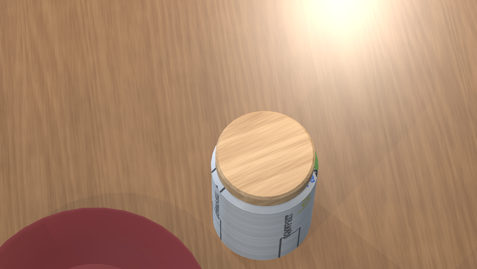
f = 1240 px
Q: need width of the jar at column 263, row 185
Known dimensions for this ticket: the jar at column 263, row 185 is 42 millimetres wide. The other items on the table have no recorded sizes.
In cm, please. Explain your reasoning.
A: Real span ~ 4.2 cm (your figure)
No estimate is needed, so the answer is 4.2 cm.
